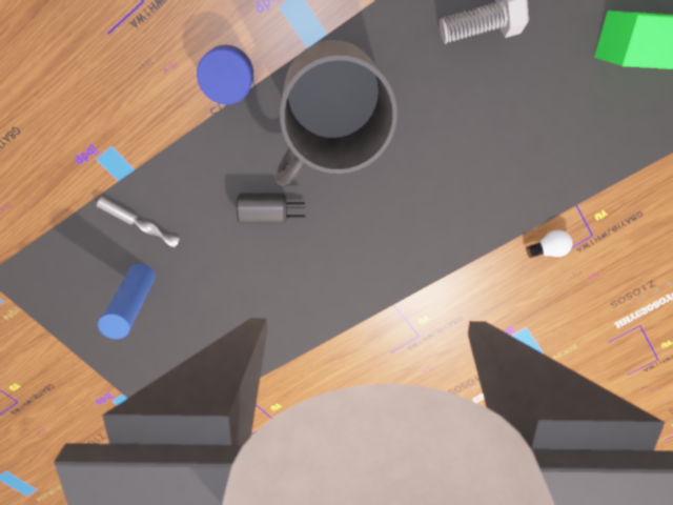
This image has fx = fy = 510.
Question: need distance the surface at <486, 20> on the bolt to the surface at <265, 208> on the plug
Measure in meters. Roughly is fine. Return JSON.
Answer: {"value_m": 0.24}

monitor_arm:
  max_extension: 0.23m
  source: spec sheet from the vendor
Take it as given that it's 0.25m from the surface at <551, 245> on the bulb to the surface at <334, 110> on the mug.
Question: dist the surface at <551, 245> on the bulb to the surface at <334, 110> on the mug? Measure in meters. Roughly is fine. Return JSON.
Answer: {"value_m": 0.25}

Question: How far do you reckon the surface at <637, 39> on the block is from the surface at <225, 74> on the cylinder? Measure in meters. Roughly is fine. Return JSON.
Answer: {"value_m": 0.32}

